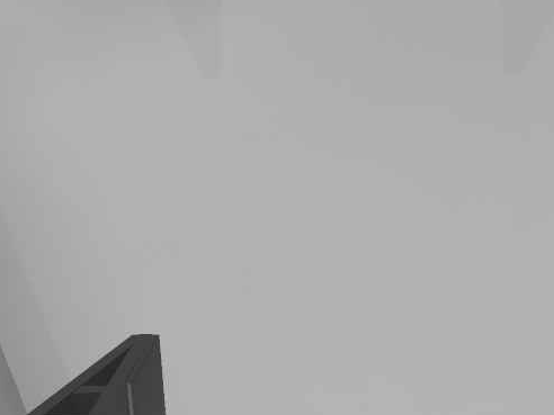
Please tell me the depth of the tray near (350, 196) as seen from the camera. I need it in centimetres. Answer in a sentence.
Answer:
The depth of the tray near (350, 196) is 22.9 cm.
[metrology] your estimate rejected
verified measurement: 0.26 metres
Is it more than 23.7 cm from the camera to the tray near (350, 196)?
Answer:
Yes
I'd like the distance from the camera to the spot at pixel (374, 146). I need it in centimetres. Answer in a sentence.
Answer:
The distance from the camera to the spot at pixel (374, 146) is 26.3 cm.
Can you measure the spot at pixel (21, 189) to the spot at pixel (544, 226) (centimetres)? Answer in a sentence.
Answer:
Taking depth into account, the spot at pixel (21, 189) and the spot at pixel (544, 226) are 15.6 cm apart.
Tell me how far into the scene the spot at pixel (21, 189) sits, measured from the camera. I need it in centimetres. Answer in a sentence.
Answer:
The camera sees the spot at pixel (21, 189) at a depth of 27 cm.
